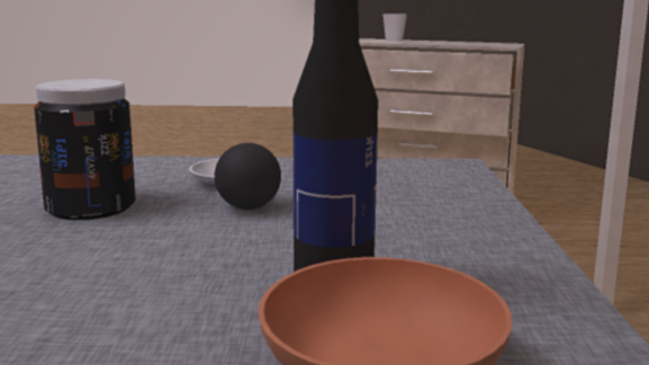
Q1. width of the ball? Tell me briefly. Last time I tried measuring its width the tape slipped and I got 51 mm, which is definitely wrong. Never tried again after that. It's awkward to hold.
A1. About 64 mm across.

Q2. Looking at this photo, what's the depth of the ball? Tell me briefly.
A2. About 612 mm.

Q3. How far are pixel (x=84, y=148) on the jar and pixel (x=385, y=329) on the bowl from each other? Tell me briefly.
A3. Straight line: 342 mm.

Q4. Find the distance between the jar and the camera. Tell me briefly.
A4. Somewhere near 590 mm.

